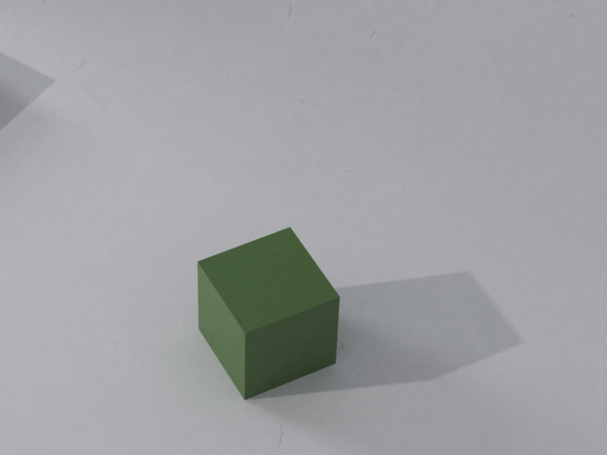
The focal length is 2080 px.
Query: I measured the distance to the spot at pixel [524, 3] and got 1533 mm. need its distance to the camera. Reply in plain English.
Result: It's 1533 mm away.
